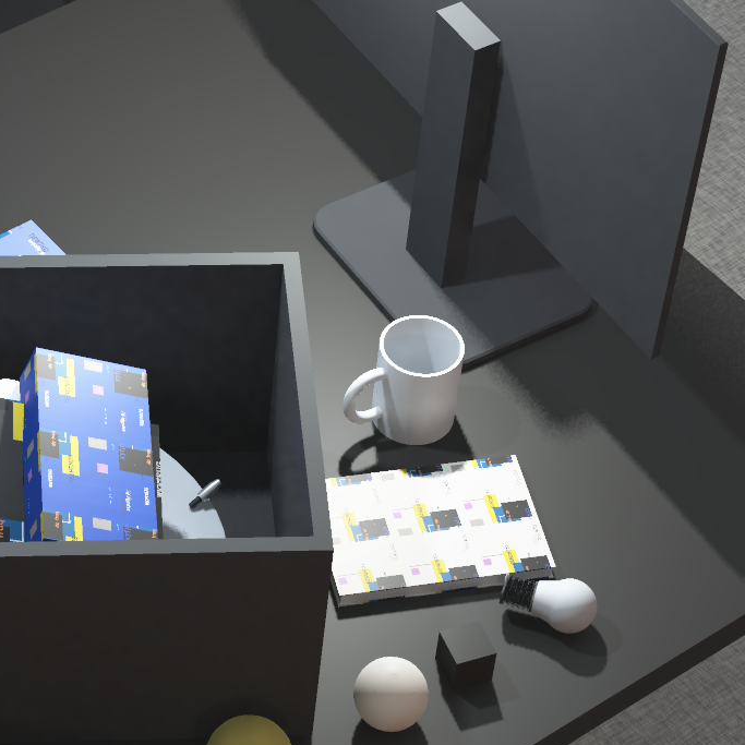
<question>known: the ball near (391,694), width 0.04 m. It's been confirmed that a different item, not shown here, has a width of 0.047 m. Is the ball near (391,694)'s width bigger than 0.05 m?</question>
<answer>no</answer>
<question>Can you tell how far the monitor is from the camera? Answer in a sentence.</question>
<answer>It's 1.77 m away.</answer>
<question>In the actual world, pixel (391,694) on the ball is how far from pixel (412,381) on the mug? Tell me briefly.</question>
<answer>0.22 m</answer>
